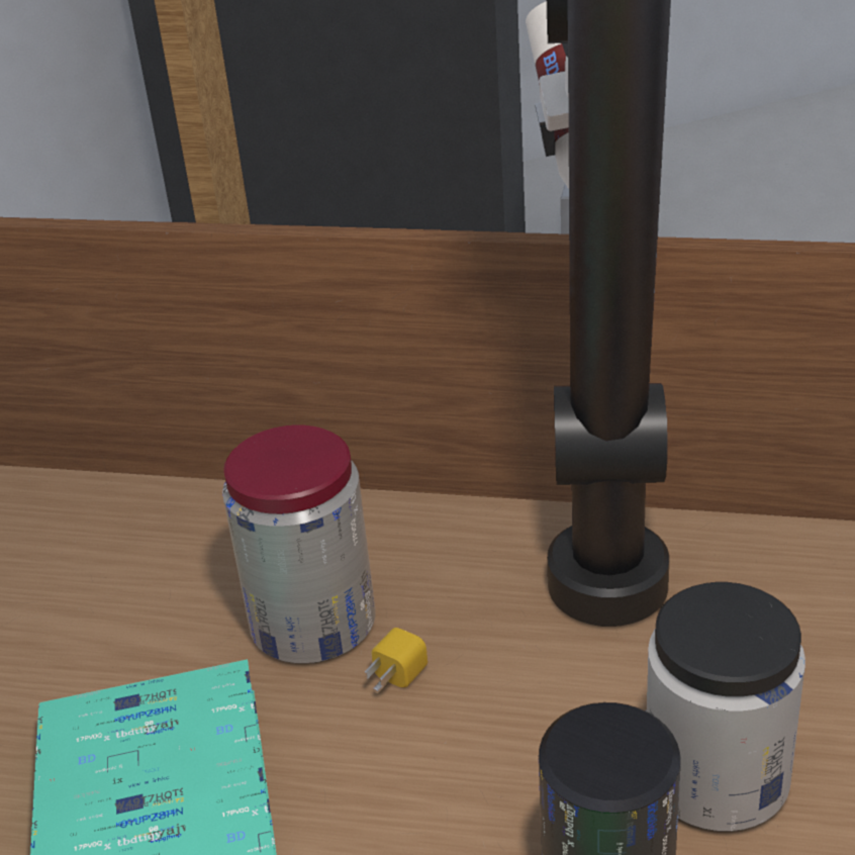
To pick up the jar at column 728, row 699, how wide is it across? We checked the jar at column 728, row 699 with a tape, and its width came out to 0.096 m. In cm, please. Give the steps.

True span = 9.6 cm (given)
Answer: 9.6 cm
